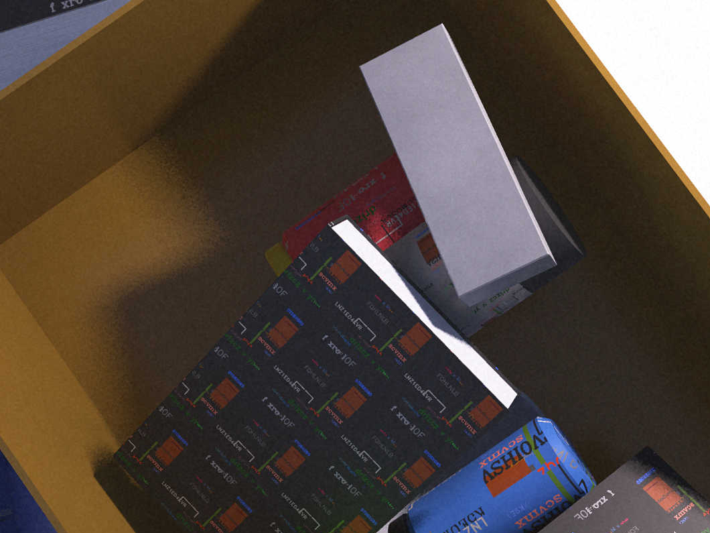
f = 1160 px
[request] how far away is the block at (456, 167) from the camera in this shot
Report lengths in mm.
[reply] 674 millimetres.
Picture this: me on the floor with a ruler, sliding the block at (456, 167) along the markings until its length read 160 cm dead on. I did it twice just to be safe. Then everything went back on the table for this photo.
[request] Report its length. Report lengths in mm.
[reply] Roughly 161 millimetres. The 160 cm figure must have the wrong number or unit.
